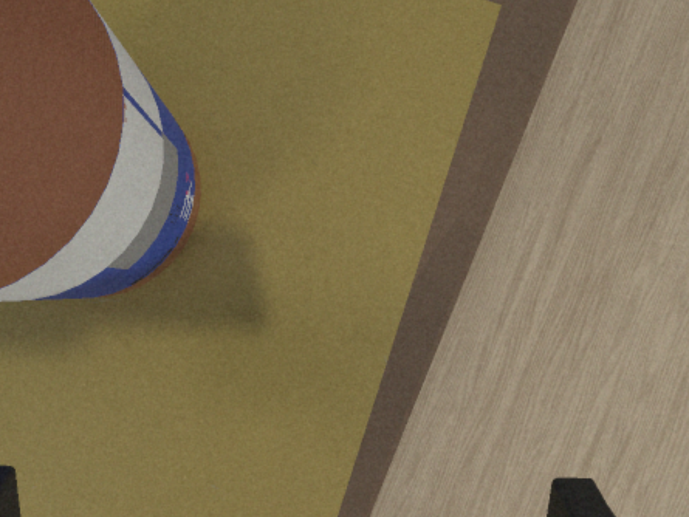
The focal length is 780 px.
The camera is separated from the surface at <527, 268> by 1069 millimeters.
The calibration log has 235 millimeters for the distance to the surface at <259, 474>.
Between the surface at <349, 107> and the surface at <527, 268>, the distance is 866 millimeters.
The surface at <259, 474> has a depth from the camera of 235 millimeters.
